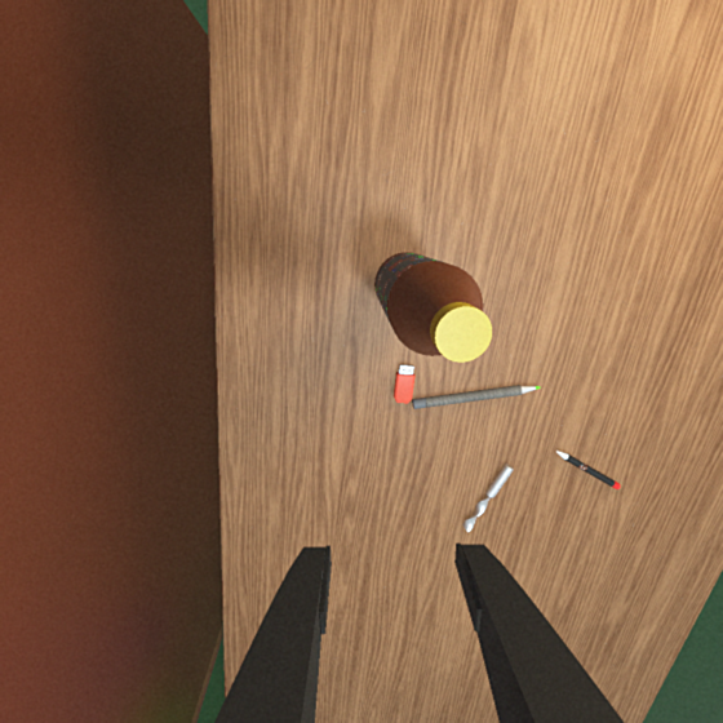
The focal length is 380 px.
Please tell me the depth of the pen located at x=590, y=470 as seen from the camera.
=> 46.6 centimetres, roughly.
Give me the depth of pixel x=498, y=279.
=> Maybe 39.4 centimetres.
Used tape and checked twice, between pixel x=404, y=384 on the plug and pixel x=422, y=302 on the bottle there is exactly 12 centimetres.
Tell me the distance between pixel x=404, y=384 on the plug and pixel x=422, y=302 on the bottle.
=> It comes to 12 centimetres.
